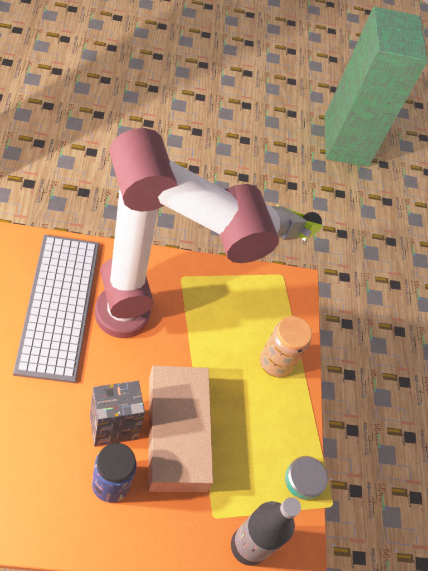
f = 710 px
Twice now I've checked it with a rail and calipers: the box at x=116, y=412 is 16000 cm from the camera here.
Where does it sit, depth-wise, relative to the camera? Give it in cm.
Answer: Roughly 133 cm. The 16000 cm figure must have the wrong number or unit.
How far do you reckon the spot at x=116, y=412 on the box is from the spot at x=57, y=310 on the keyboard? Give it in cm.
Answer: 35 cm
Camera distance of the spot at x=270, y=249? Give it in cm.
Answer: 124 cm
